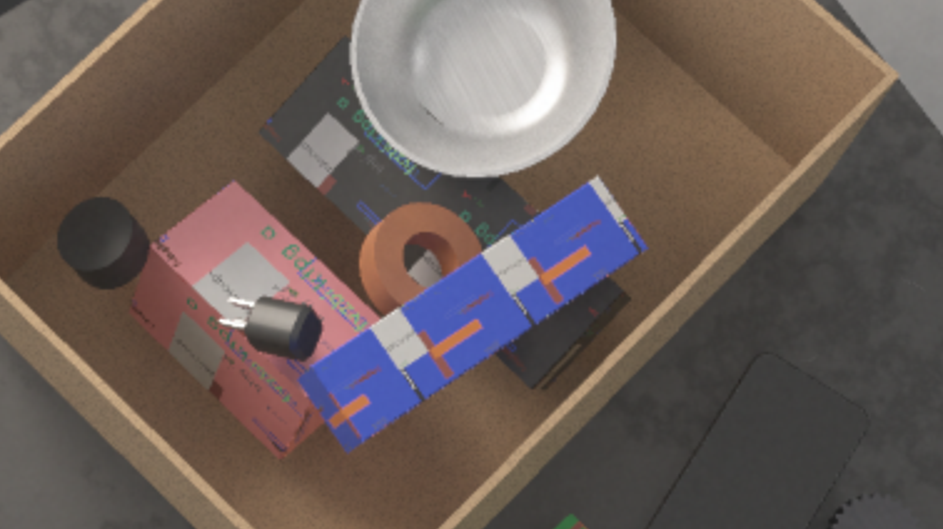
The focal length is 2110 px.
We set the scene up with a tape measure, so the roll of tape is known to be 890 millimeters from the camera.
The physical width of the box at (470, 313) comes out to 36 millimeters.
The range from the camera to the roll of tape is 890 millimeters.
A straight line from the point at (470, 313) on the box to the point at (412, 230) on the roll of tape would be 57 millimeters long.
